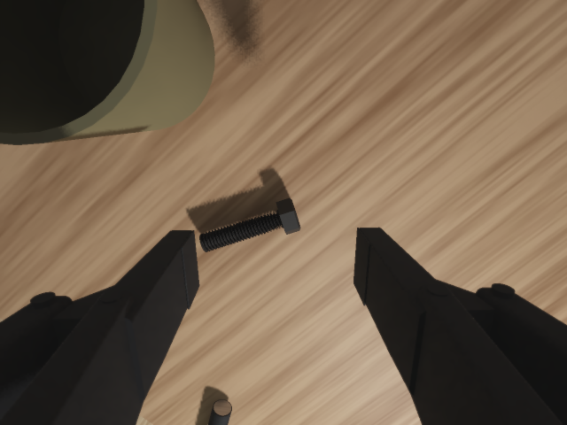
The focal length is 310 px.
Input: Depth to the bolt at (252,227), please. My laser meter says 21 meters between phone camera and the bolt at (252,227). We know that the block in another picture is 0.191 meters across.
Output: About 0.185 meters, going by the photo. Is 21 meters a typo?
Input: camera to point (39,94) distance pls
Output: I'd say 0.132 meters.
